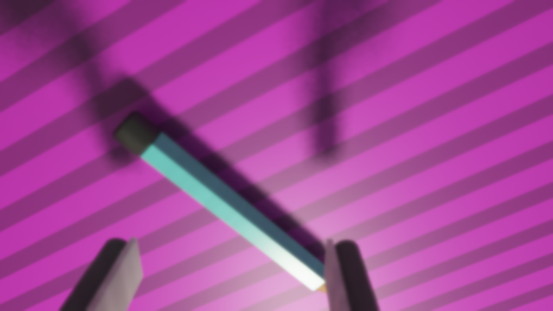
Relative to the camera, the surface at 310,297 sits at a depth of 0.124 m.
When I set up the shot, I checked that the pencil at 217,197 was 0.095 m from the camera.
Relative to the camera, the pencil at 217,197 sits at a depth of 0.095 m.
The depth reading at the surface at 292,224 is 0.11 m.
